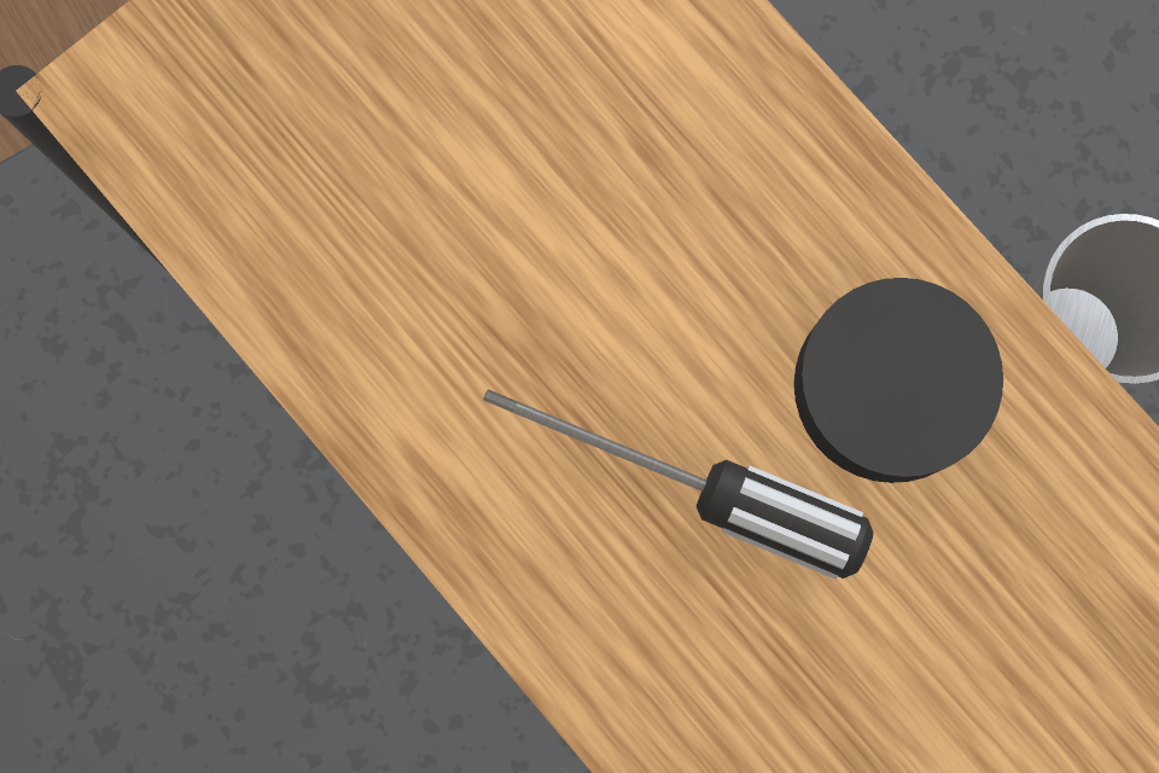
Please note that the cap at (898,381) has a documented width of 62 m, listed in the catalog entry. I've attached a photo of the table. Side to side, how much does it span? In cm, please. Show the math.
62 m can't be right, so I'll go by the picture.
Distance from the camera ≈ 52.5 cm
Edges: (825, 454), (971, 308)
Span in pixels = √((971 − 825)² + (454 − 308)²) = 206 px
Focal length ≈ 1750 px
True span = distance from the camera × span in pixels / focal length = 52.5 × 206 / 1750 = 6.2 cm
